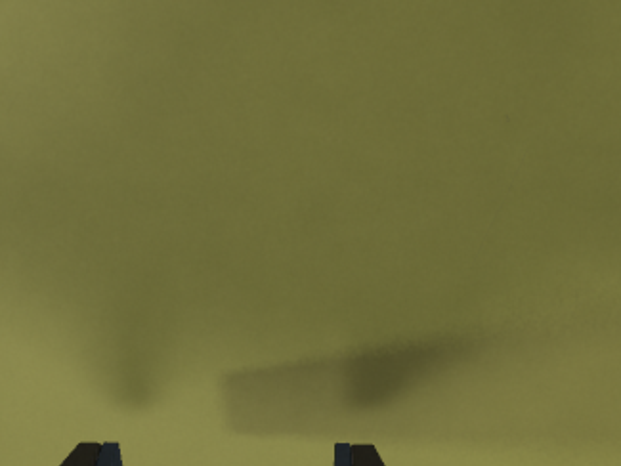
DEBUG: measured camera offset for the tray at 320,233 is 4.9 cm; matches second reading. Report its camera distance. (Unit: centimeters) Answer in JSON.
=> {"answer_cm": 4.9}
